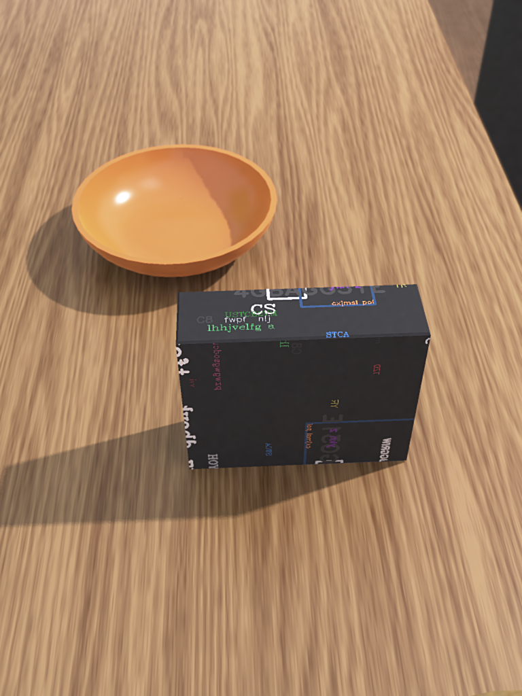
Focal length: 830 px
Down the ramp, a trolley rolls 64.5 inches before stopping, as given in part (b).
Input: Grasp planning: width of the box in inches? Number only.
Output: 3.5
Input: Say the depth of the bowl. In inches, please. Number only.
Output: 18.3
